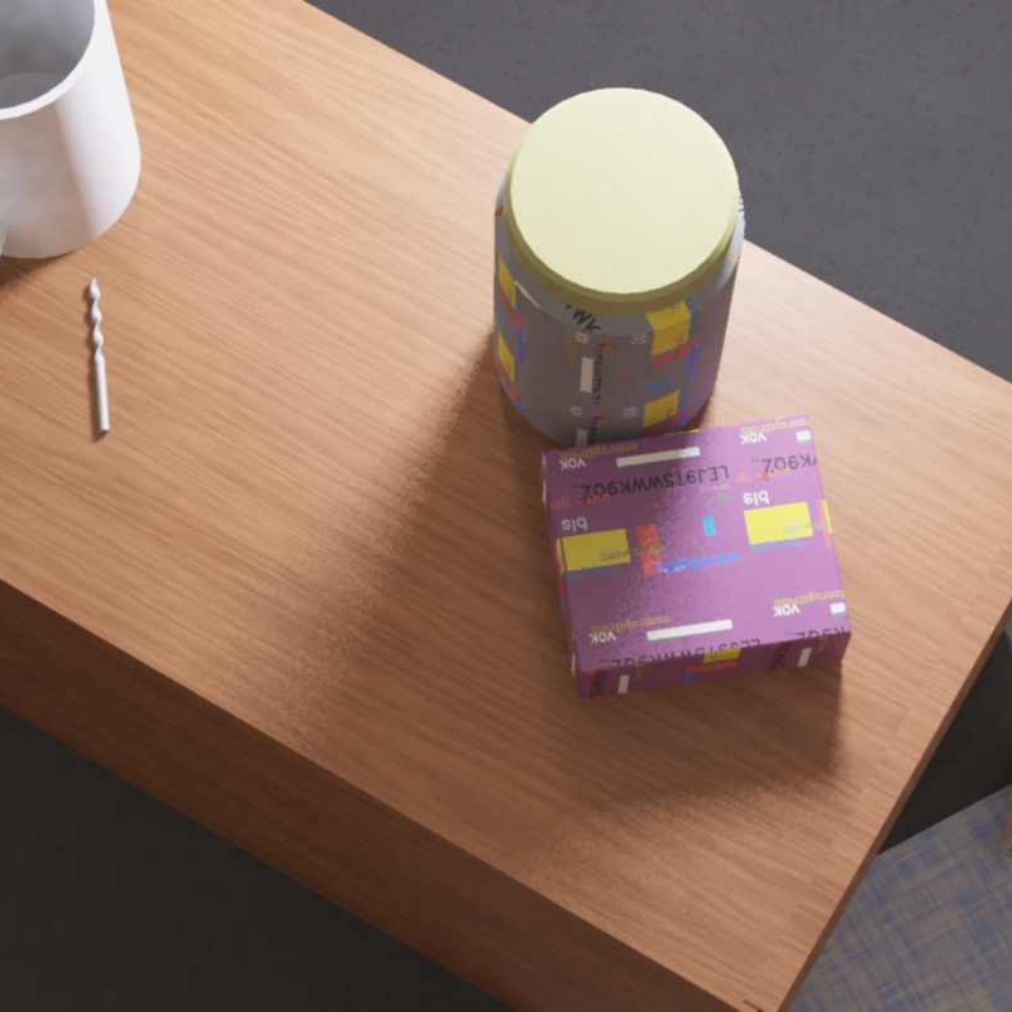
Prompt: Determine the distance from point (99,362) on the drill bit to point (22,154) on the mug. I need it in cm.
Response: 8.5cm

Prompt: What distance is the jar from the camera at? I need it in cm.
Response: 91.9cm

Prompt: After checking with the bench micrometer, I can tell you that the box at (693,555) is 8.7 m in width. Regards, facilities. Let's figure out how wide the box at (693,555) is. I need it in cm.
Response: About 8.7cm, going by the photo. Is 8.7 m a typo?

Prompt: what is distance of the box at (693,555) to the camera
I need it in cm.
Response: 99cm

